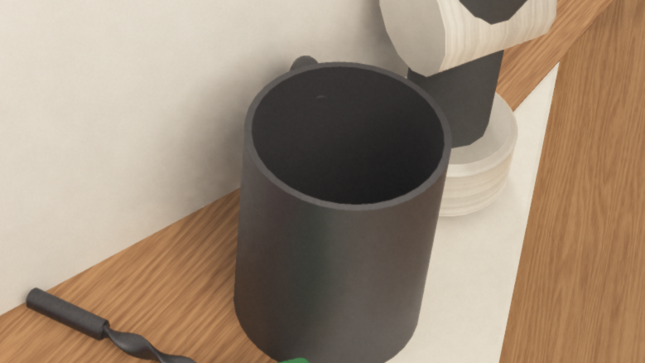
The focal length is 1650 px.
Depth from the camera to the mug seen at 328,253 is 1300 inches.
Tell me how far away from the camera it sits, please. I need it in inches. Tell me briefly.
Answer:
That 1300 inches doesn't fit this picture. I'd estimate 25.8 inches.
